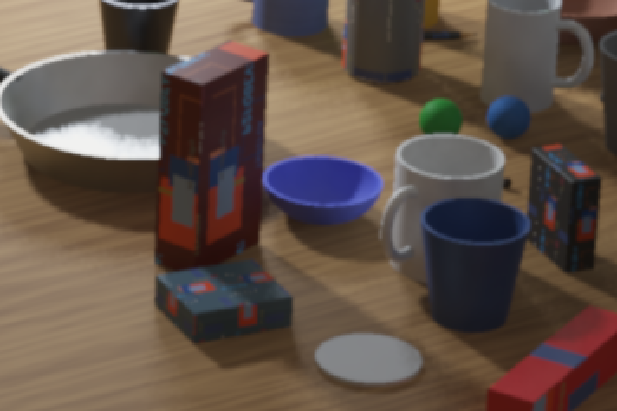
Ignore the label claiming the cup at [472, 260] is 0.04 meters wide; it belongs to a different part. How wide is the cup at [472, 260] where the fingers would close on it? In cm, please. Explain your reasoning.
Distance from the camera ≈ 332.1 cm
Opposite edges: (425, 265), (520, 265)
Span in pixels = 520 − 425 = 95 px
Focal length ≈ 4050 px
True span = distance from the camera × span in pixels ÷ focal length = 332.1 × 95 ÷ 4050 = 7.8 cm
